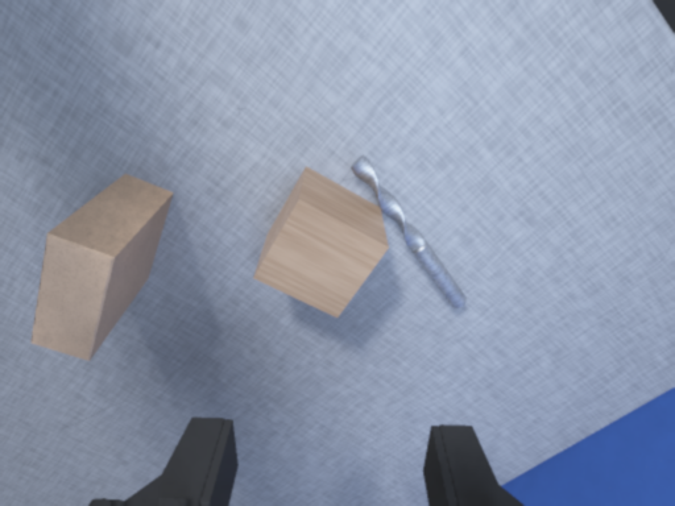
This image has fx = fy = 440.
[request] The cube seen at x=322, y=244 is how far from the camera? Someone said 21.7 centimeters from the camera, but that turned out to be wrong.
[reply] Looks like 20.7 centimeters.
